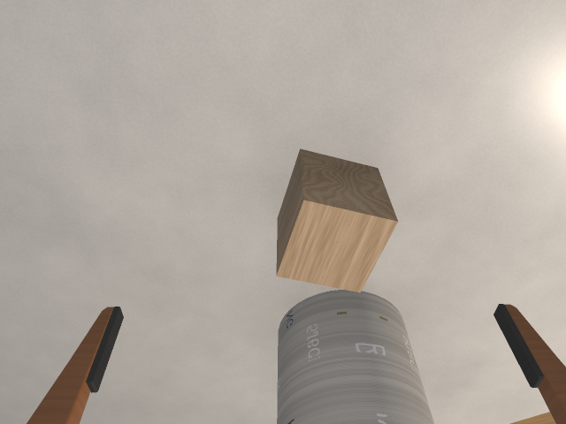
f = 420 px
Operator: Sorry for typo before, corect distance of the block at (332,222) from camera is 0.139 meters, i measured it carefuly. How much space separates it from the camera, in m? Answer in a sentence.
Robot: I'll go with the given 0.139 meters.
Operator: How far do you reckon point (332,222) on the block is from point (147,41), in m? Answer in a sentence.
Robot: It comes to 0.087 meters.
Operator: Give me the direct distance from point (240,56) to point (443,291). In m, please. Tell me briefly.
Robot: Straight line: 0.147 meters.
